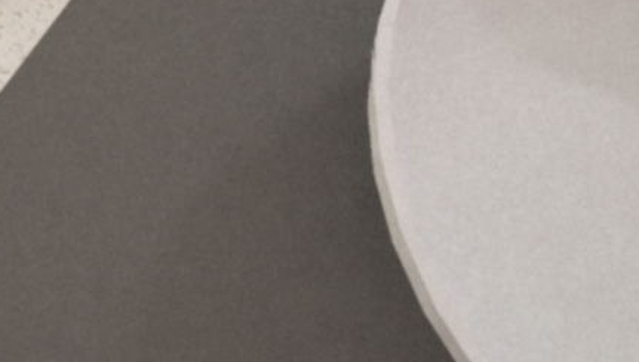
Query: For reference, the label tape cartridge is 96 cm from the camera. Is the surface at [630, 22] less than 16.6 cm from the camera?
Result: No
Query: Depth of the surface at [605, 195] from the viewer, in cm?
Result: 20.6
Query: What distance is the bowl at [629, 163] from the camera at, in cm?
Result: 21.2
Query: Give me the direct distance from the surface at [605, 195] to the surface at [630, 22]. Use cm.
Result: 5.4
